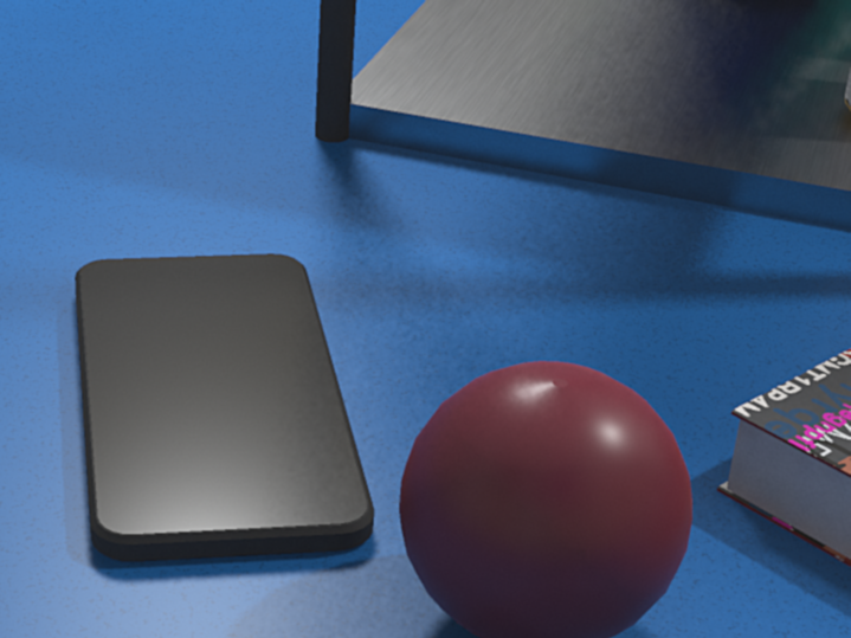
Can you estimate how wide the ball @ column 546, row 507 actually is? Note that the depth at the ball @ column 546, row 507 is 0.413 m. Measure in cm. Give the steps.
Depth ≈ 41.3 cm, as given
Edge pixels: (442, 403), (647, 608)
Apparent span = √((647 − 442)² + (608 − 403)²) = 290 px
Focal length ≈ 1850 px
True span = depth × apparent span / focal length = 41.3 × 290 / 1850 = 6.5 cm
